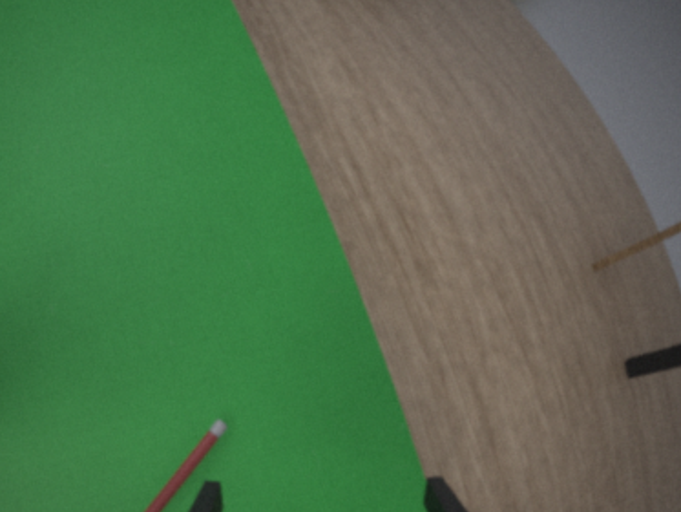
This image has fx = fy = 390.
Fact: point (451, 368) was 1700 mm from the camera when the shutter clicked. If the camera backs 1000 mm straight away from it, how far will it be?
That would be 2700 mm.
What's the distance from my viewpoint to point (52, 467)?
Point (52, 467) has a depth from the camera of 252 mm.
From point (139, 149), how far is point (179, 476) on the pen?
The 3D distance between point (179, 476) on the pen and point (139, 149) comes to 366 mm.
